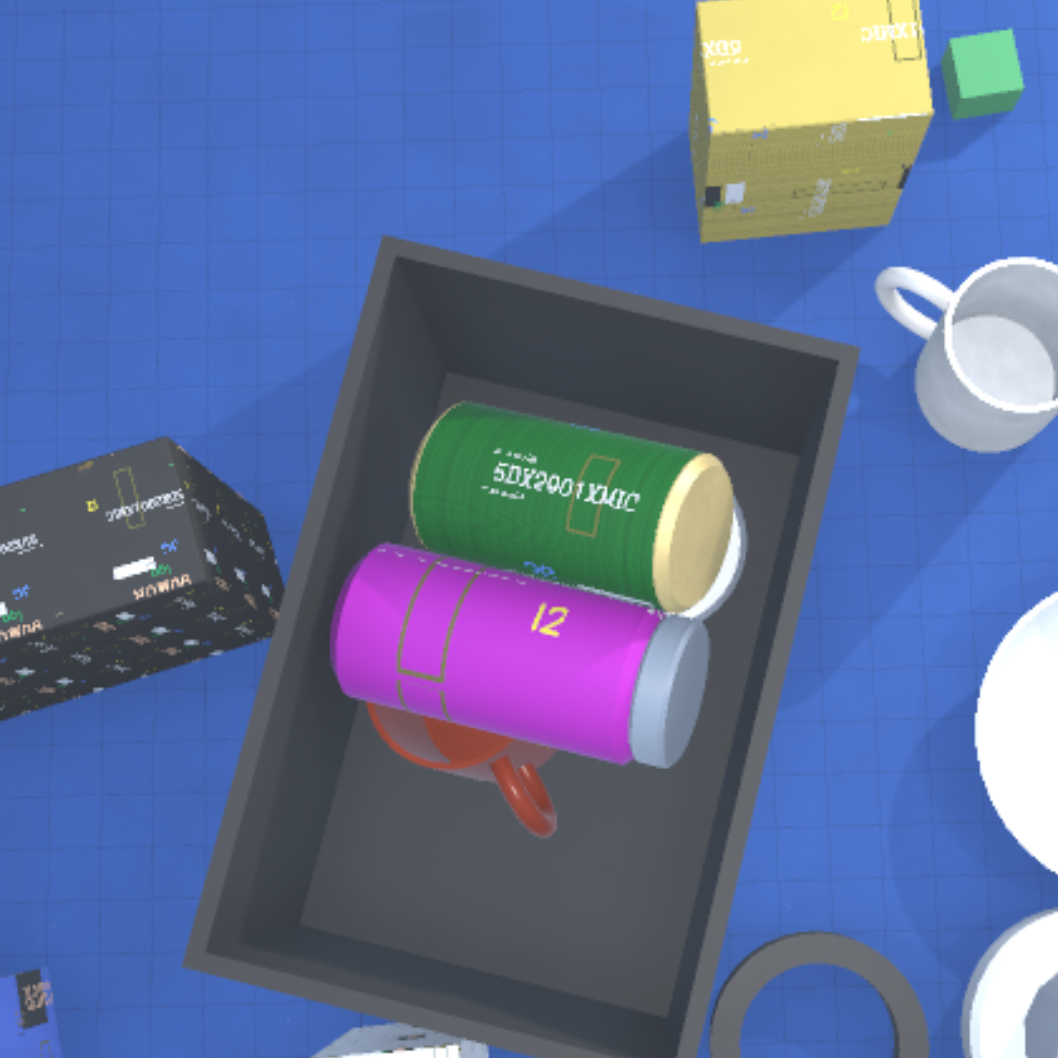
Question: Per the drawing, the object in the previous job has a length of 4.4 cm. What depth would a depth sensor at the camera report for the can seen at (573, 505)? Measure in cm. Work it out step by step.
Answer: Real size ≈ 13.2 cm
Opposite edges: (413, 464), (726, 542)
Size in pixels = √((726 - 413)² + (542 - 464)²) = 323 px
Focal length ≈ 2040 px
Depth = focal length · real size / size in pixels = 2040 · 13.2 / 323 = 83.4 cm
